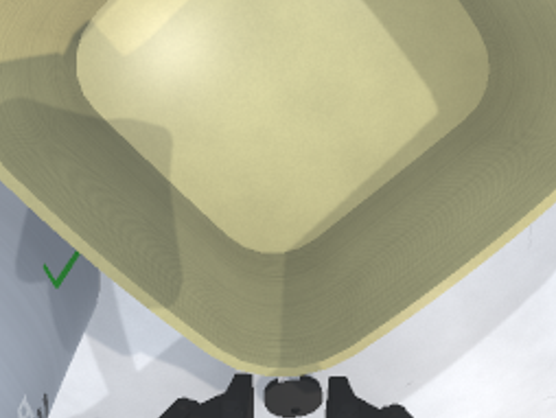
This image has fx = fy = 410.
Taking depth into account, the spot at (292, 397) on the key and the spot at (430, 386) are 0.061 metres apart.
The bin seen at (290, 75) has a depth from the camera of 0.101 metres.
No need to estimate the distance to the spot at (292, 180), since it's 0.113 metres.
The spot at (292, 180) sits 0.113 metres from the camera.
